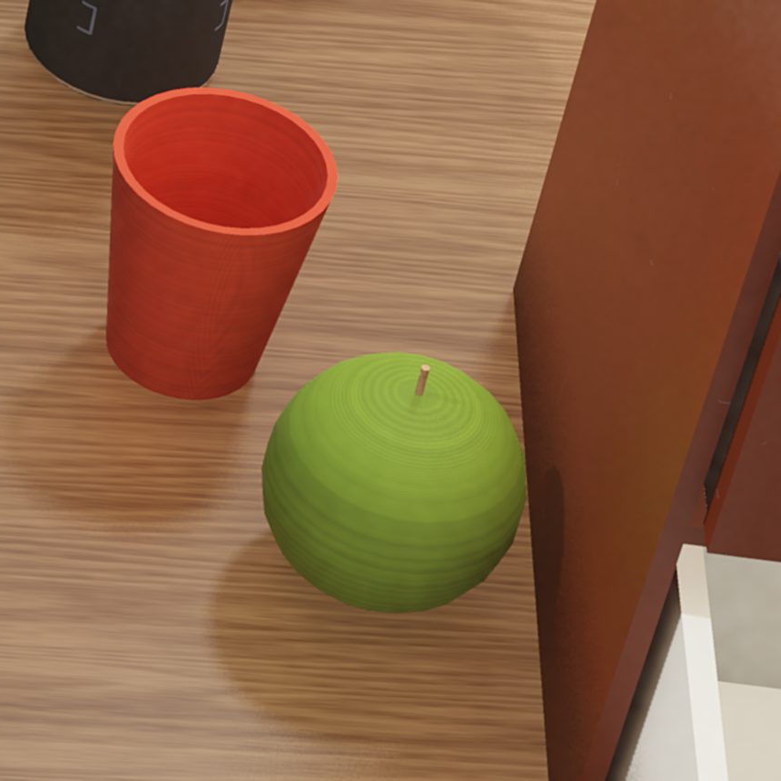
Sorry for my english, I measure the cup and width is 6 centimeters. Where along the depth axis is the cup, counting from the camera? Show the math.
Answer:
Real size = 6.0 cm (from the question)
Edges: (111, 202), (293, 283)
Apparent size = sqrt((293 - 111)^2 + (283 - 202)^2) = 199 px
Focal length: about 5090 px
Depth = focal length * real size / apparent size = 5090 * 6.0 / 199 = 153.5 cm
